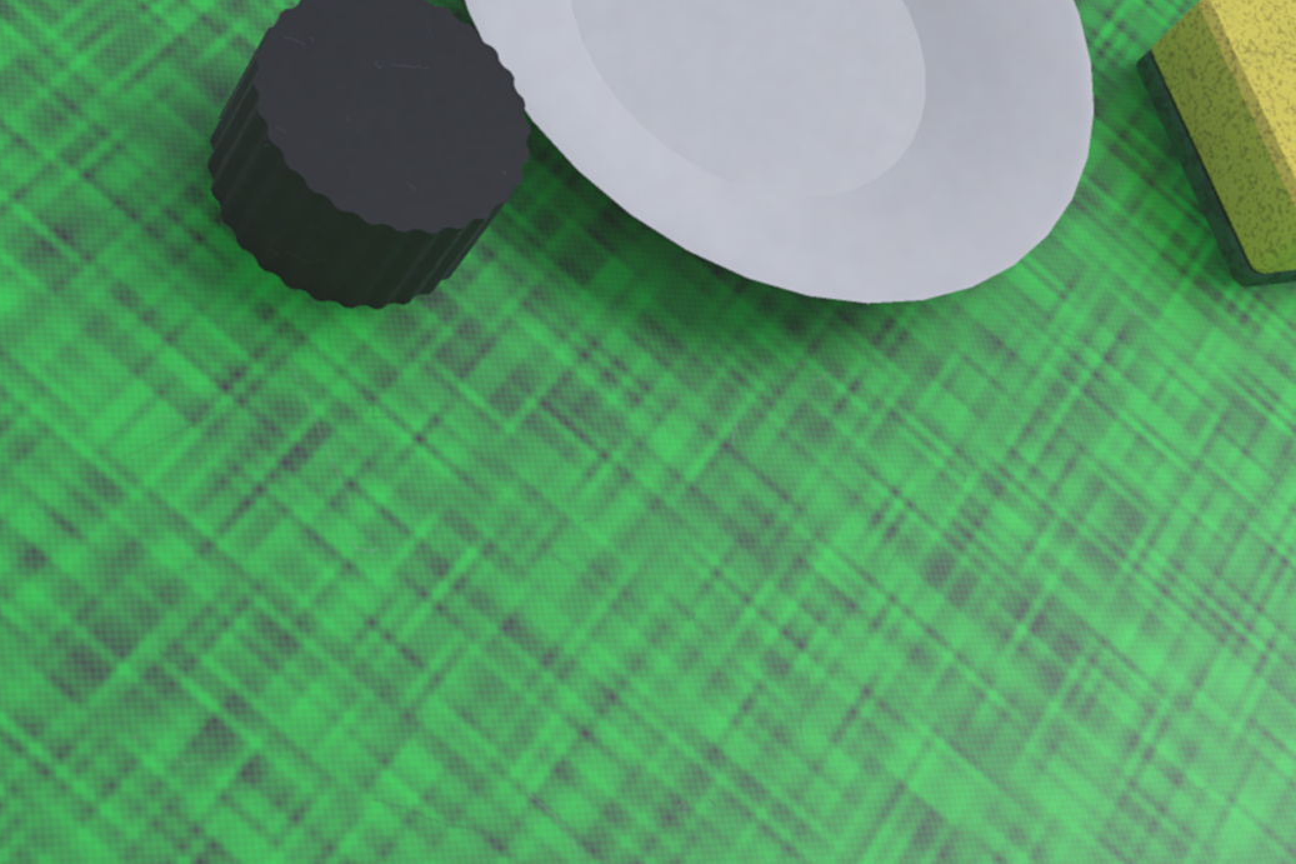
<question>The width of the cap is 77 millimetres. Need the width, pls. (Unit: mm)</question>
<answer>77 millimetres</answer>
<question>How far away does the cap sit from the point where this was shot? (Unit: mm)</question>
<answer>717 millimetres</answer>
